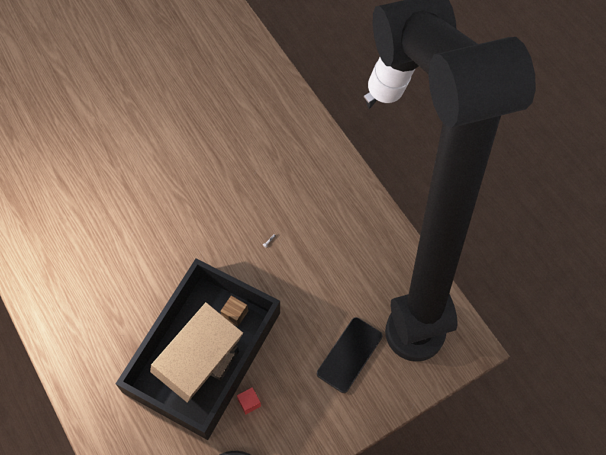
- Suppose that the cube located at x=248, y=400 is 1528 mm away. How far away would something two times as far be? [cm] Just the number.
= 305.6
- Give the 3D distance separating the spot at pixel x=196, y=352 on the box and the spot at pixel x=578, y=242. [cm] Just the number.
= 163.3
